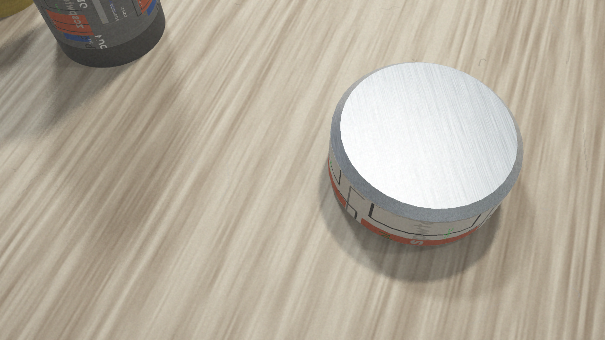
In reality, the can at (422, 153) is 8.2 centimeters wide.
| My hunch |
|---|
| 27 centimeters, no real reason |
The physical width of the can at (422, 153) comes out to 8.2 centimeters.
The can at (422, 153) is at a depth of 21.7 centimeters.
